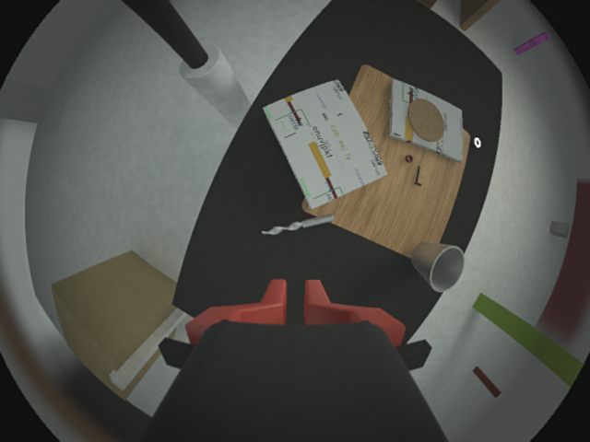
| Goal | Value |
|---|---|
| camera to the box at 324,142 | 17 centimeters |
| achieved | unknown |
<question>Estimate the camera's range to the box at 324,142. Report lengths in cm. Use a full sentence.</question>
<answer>The depth of the box at 324,142 is 24.8 centimeters.</answer>
